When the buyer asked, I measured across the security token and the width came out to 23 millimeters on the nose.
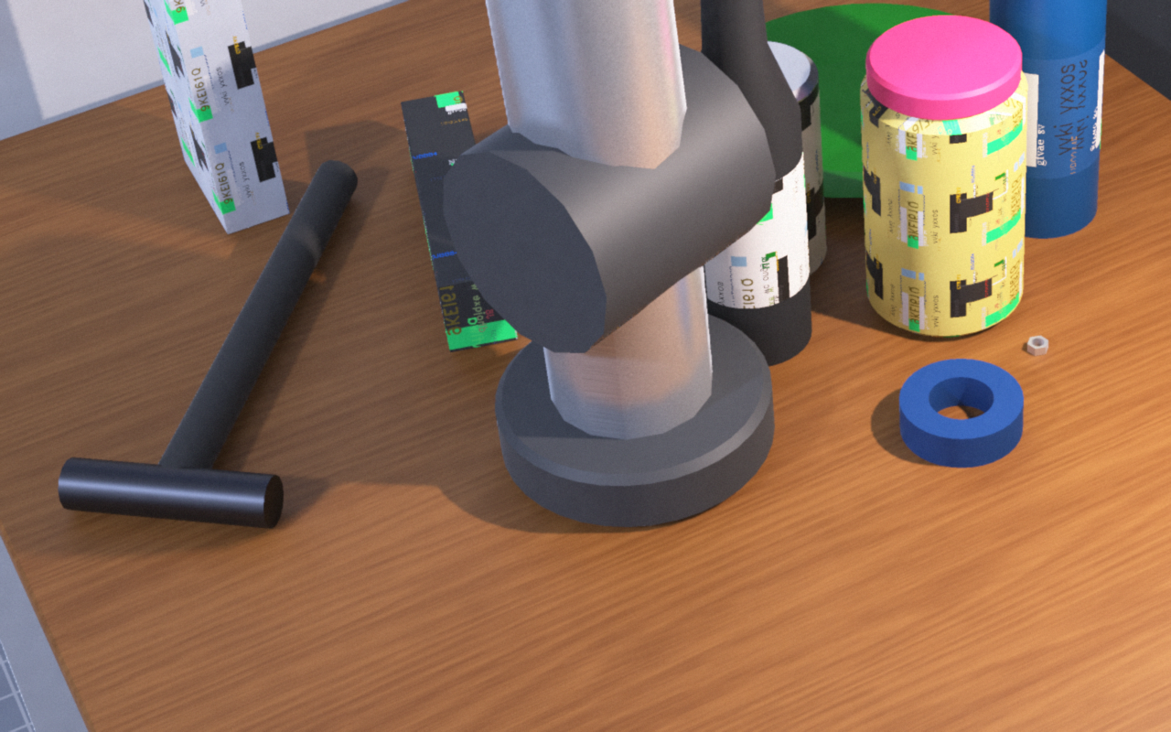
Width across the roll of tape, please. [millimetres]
approx. 60 millimeters
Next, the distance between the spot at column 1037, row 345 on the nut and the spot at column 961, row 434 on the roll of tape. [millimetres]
approx. 100 millimeters
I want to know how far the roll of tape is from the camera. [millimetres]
approx. 1118 millimeters
